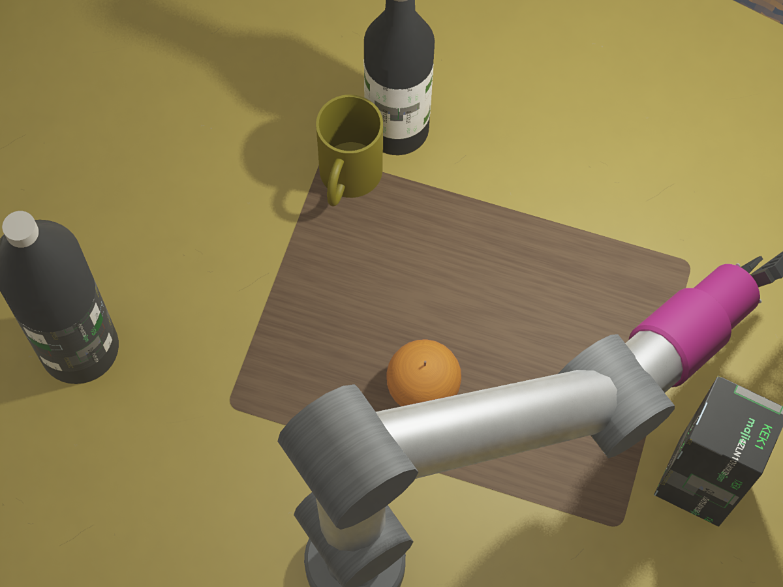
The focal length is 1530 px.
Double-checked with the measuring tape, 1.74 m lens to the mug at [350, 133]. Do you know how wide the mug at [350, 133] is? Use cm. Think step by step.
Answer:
Depth ≈ 174.0 cm, as given
Edges: (318, 152), (382, 147)
Size in pixels = √((382 - 318)² + (152 - 147)²) = 64 px
Actual size = depth × size in pixels / focal length = 174.0 × 64 / 1530 = 7.3 cm
